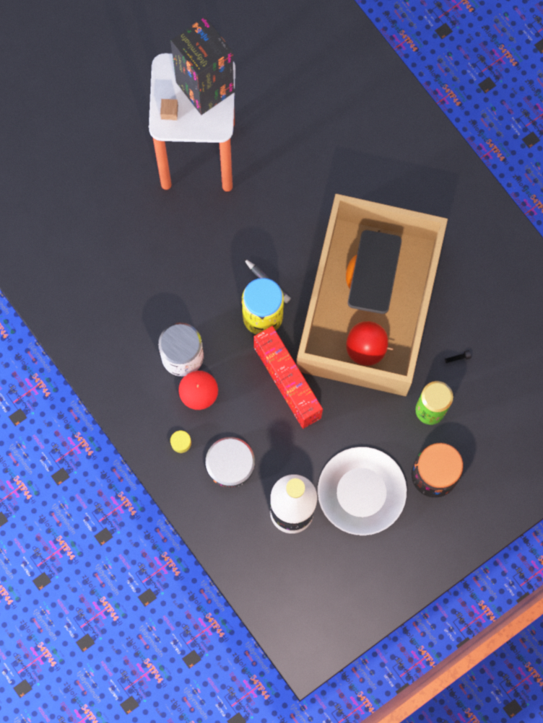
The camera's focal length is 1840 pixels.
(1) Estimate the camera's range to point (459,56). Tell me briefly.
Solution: 13.3 ft or so.
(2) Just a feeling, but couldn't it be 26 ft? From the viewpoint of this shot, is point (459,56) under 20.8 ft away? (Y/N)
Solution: Y
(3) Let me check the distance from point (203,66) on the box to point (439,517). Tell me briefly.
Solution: 3 ft
